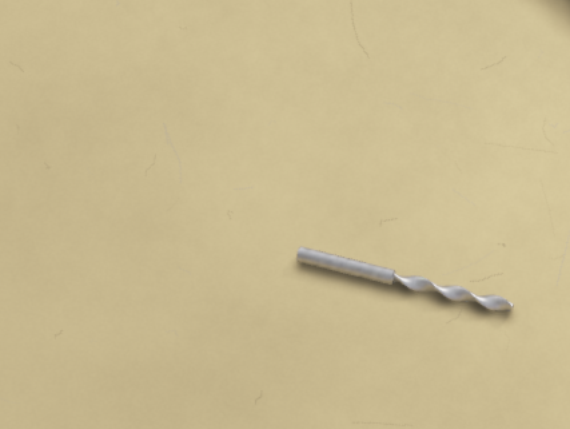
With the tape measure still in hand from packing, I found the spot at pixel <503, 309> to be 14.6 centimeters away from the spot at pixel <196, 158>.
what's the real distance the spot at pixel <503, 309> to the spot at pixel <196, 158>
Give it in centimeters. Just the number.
14.6

